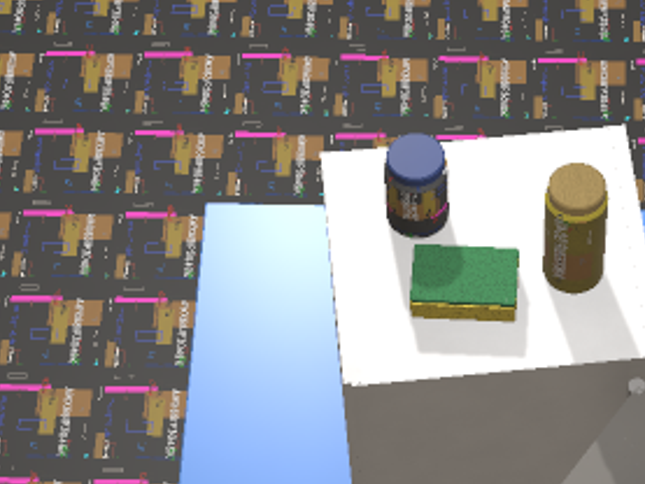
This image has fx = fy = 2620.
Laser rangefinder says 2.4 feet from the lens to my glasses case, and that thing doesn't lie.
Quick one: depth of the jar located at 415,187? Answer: 8.7 feet
